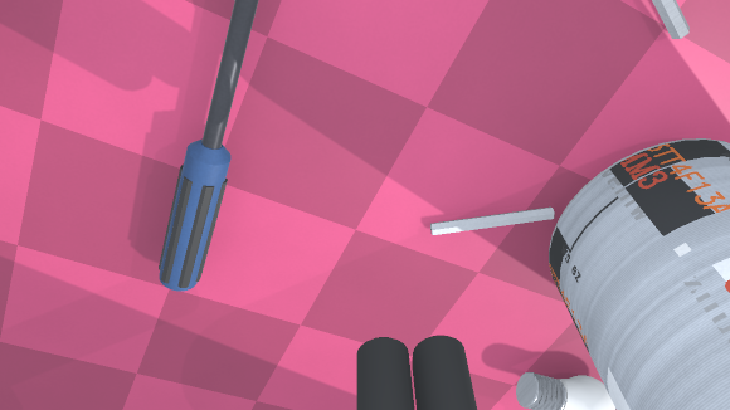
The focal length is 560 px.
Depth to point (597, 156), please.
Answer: Roughly 171 millimetres.
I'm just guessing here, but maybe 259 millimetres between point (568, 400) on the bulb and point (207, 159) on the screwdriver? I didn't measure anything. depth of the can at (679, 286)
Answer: Somewhere near 130 millimetres.
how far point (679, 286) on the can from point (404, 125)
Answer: Roughly 81 millimetres.
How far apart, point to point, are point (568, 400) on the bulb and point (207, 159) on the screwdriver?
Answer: approx 161 millimetres
